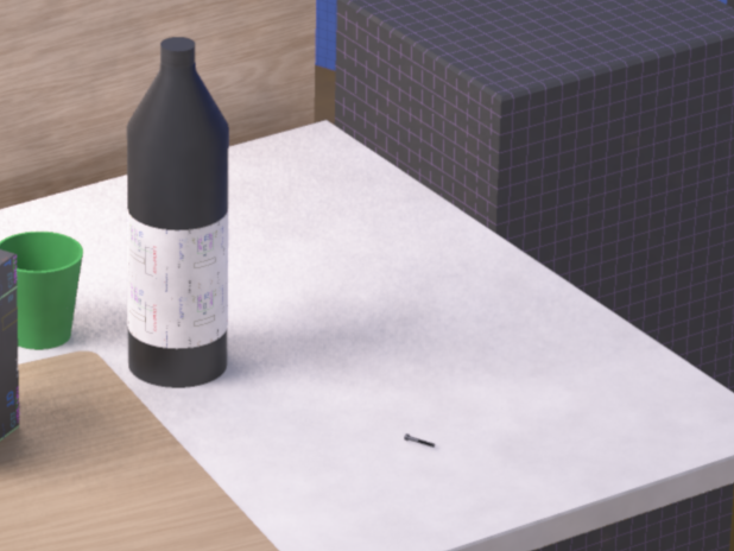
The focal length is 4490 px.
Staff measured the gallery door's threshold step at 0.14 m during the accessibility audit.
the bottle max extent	0.32 m
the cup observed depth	3.95 m
